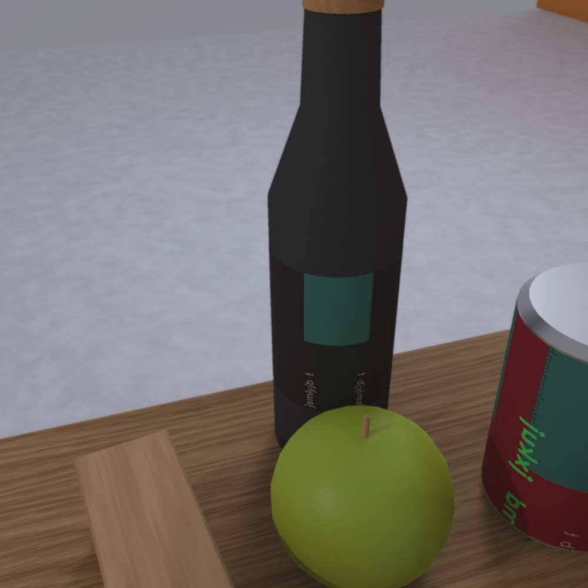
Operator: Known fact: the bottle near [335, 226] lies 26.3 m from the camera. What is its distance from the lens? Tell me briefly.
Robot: I think there's been a mix-up: it looks like 26.3 cm, not 26.3 m.
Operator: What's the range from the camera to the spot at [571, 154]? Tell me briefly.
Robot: Maybe 256.8 cm.
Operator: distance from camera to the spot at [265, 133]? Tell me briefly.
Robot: Looks like 278.6 cm.
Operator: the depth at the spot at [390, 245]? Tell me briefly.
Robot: 27.8 cm from the camera.
